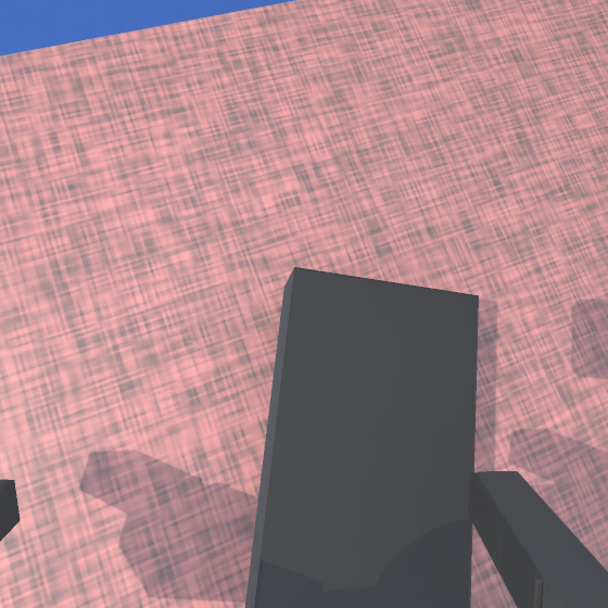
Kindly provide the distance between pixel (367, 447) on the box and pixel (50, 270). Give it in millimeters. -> 107
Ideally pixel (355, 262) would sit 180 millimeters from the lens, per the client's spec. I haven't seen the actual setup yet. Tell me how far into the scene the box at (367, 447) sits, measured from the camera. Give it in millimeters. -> 129
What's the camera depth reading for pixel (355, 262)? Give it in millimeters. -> 166
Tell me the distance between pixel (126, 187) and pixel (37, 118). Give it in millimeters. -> 36
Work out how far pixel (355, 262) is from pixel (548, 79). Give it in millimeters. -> 115
